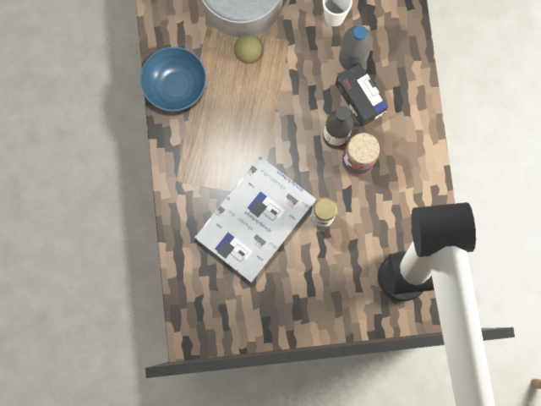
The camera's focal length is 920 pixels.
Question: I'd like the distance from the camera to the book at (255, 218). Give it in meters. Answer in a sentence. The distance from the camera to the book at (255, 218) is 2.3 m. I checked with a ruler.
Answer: The depth of the book at (255, 218) is 2.3 m.

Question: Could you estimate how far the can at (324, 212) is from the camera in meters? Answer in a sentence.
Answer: The z-distance from the camera to the can at (324, 212) is 2.18 m.

